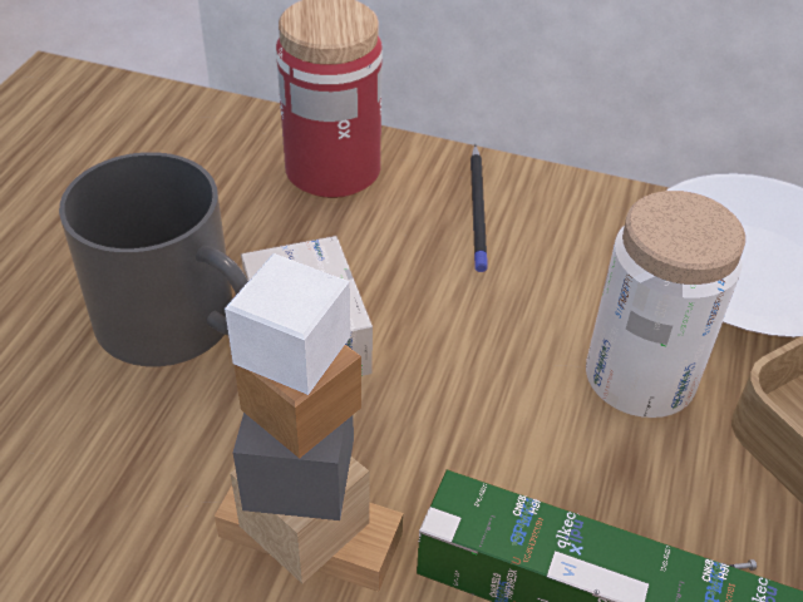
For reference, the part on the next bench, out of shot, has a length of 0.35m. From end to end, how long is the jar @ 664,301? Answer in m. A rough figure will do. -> approximately 0.14m
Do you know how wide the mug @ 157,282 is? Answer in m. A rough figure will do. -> approximately 0.09m
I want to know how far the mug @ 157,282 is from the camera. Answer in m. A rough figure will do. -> approximately 0.57m
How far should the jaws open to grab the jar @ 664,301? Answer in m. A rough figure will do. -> approximately 0.07m
